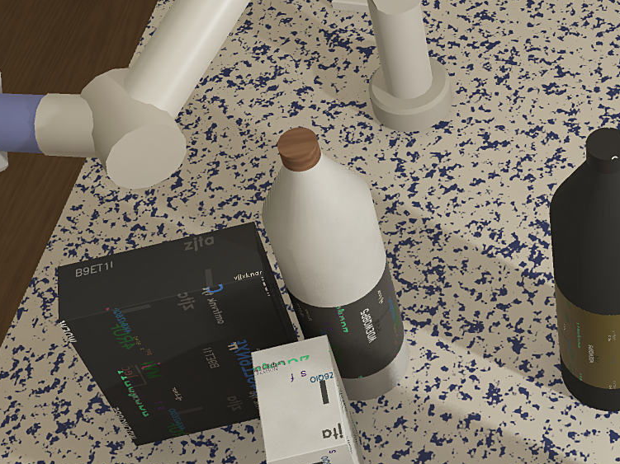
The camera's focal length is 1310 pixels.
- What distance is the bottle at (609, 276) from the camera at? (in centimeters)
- Around 97 centimeters
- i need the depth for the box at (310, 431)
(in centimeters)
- Around 100 centimeters
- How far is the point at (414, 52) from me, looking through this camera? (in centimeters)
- Around 130 centimeters
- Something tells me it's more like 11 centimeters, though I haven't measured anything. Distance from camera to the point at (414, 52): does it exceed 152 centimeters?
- Nope
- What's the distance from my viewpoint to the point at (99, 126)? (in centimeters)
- Around 100 centimeters
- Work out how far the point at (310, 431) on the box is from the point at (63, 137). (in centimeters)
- Around 30 centimeters
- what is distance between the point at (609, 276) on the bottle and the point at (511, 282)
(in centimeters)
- Around 27 centimeters
